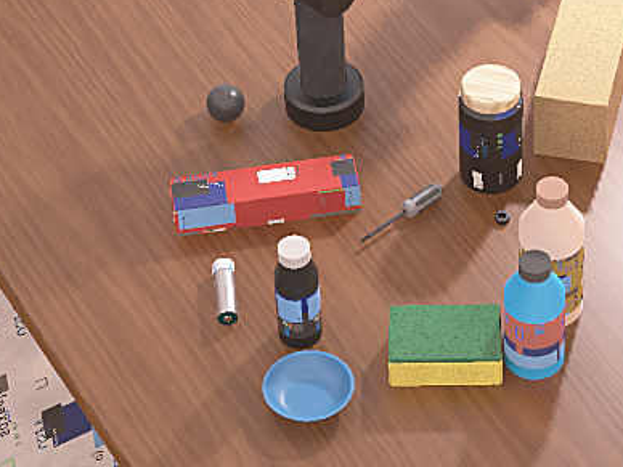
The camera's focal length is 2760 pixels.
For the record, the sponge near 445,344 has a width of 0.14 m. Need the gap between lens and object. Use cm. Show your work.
Real span ≈ 14.0 cm (as stated)
Opposite edges: (389, 345), (500, 345)
Span in the image = 500 - 389 = 111 px
Distance from the camera = focal length × real span / span in the image = 2760 × 14.0 / 111 = 348.1 cm
